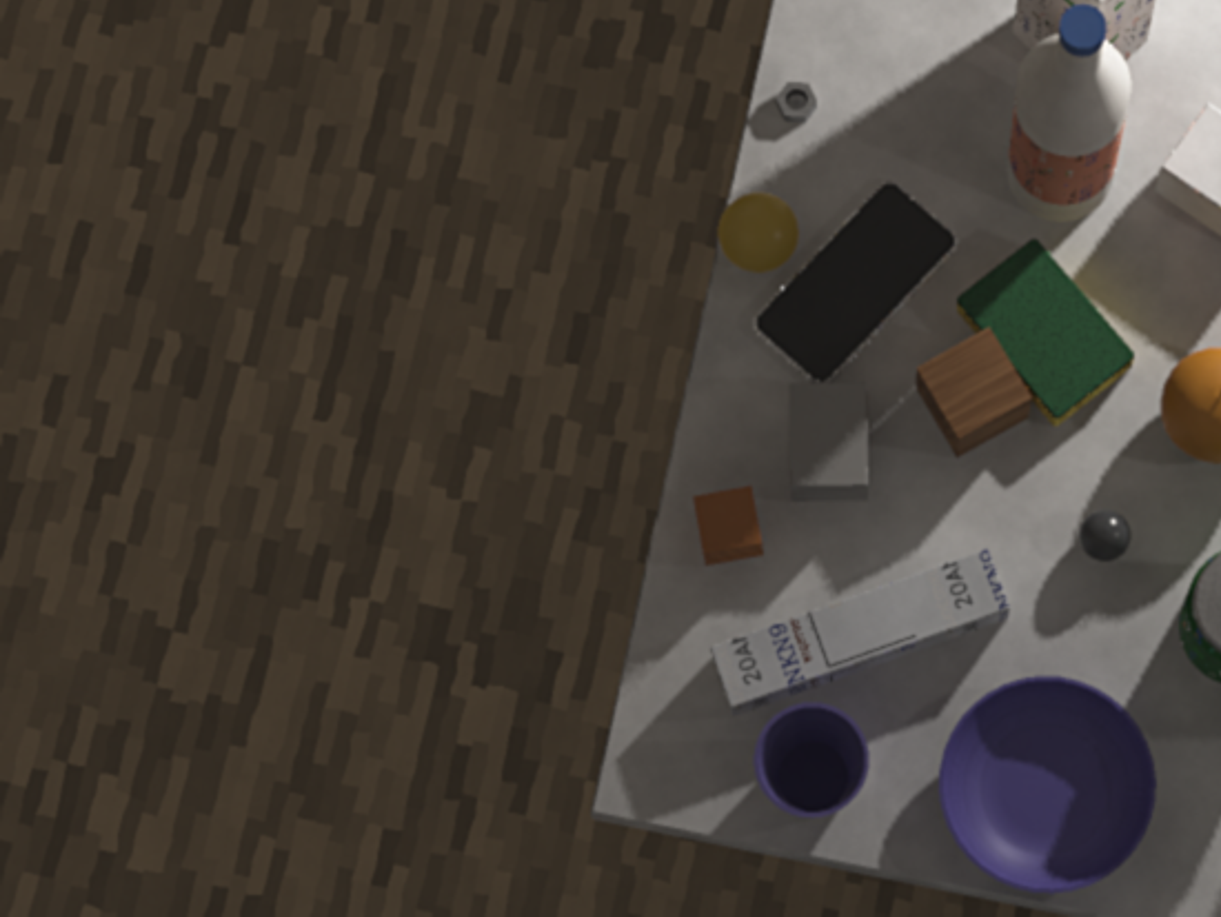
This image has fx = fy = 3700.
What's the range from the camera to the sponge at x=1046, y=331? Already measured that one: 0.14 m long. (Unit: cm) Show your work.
Real size ≈ 14.0 cm (as stated)
Edge pixels: (993, 270), (1097, 394)
Apparent size = √((1097 − 993)² + (394 − 270)²) = 162 px
Distance from the camera = focal length × real size ÷ apparent size = 3700 × 14.0 ÷ 162 = 319.8 cm
